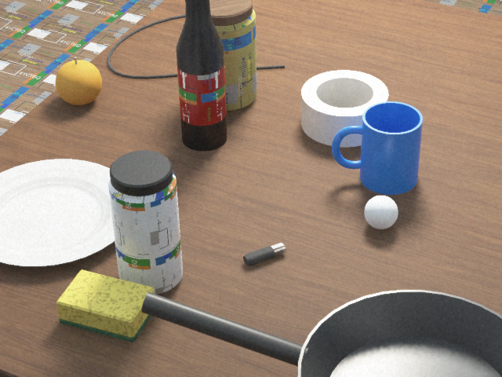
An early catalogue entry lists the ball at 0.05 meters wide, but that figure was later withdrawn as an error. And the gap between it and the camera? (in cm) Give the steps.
True span ≈ 3.8 cm
Edge pixels: (369, 200), (392, 223)
Span in the image = √((392 - 369)² + (223 - 200)²) = 33 px
Focal length ≈ 1130 px
Depth = focal length · true span / span in the image = 1130 · 3.8 / 33 = 130.1 cm
